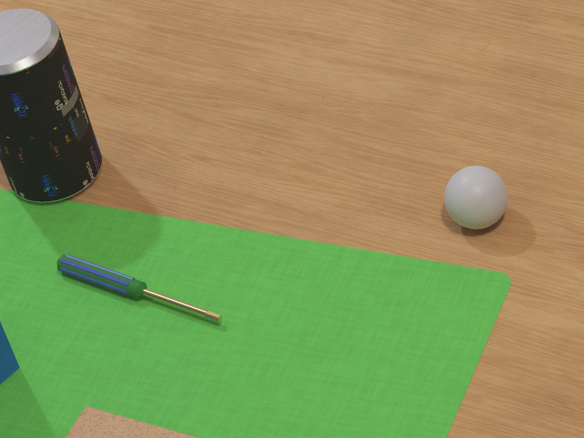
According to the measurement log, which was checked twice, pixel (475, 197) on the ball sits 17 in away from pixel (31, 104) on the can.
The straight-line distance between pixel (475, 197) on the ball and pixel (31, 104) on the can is 17 in.
